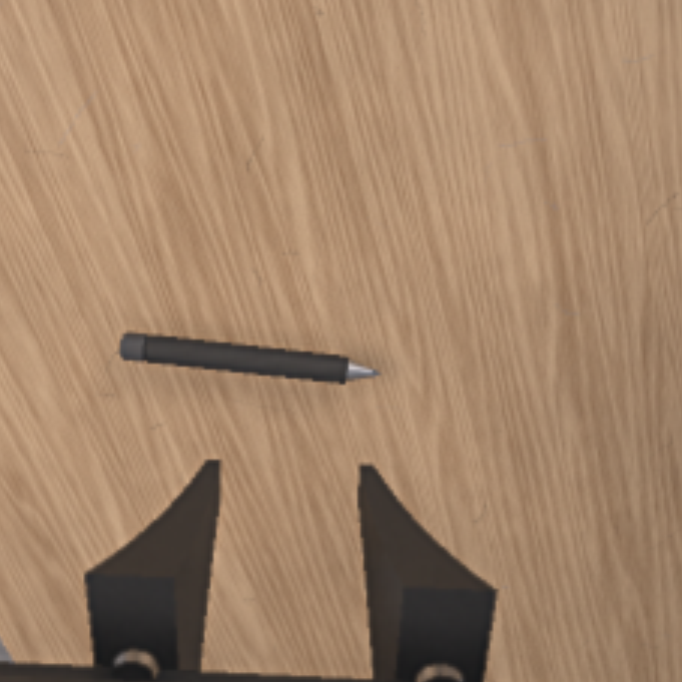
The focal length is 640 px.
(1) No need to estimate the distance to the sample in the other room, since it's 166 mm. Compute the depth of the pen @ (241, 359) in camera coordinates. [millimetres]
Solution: 206
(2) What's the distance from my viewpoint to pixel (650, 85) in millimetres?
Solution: 191
